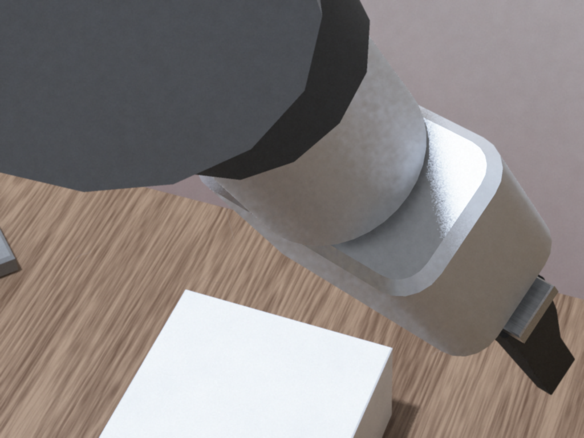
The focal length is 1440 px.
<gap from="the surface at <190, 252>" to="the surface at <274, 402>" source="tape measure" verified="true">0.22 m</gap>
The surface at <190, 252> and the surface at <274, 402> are 0.22 m apart.
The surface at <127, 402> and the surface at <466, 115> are 0.543 m apart.
